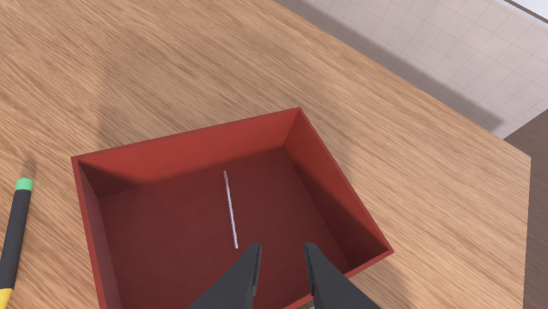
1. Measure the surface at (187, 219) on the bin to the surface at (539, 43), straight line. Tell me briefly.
Roughly 57.9 centimetres.
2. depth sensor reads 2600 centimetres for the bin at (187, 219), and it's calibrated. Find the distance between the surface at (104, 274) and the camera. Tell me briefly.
18.5 centimetres or so.
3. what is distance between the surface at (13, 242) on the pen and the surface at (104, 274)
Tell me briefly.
My estimate is 9.3 centimetres.
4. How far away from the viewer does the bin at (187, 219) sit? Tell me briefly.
It looks closer to 26.7 centimetres, so I'd double-check that 2600 centimetres.
